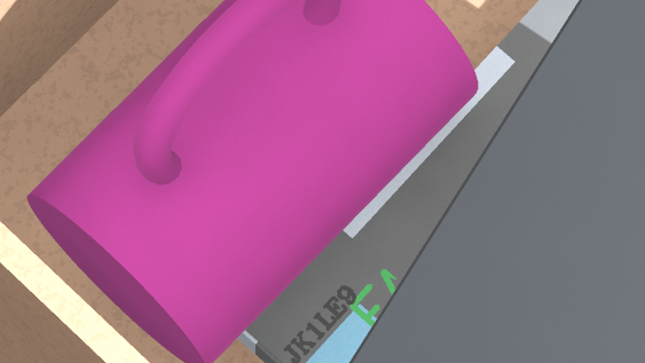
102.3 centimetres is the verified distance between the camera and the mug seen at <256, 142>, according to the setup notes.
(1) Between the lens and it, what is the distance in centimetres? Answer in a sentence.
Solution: The depth is 102.3 centimetres.
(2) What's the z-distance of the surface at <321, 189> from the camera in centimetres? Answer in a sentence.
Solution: The camera is 103.4 centimetres from the surface at <321, 189>.
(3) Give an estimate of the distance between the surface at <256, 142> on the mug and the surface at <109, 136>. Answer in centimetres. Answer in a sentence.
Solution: It comes to 5 centimetres.
